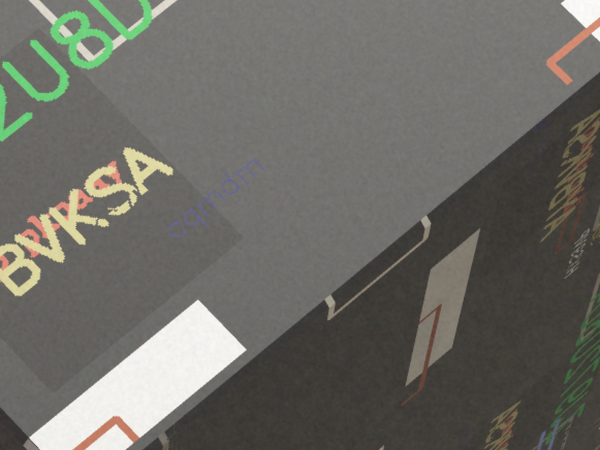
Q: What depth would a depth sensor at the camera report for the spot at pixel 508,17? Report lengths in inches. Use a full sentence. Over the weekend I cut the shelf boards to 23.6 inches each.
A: Along the camera's viewing axis, the spot at pixel 508,17 is 18.1 inches out.
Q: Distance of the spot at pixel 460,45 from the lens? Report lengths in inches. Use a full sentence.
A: Measured from the camera, the spot at pixel 460,45 is 18 inches away.
